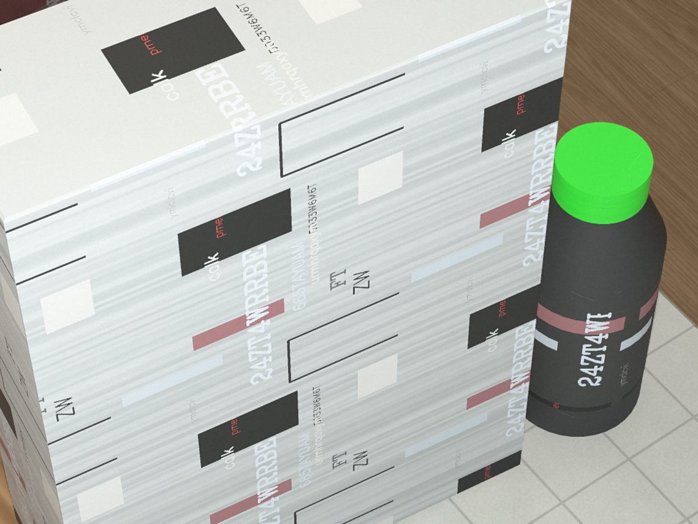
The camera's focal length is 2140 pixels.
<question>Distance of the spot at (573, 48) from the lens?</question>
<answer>About 1.882 m.</answer>
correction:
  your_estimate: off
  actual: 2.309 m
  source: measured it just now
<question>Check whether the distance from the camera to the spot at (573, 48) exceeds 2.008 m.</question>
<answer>Yes.</answer>
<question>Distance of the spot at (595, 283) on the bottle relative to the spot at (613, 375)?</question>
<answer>About 0.063 m.</answer>
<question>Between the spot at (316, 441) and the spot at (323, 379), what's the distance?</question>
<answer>About 0.037 m.</answer>
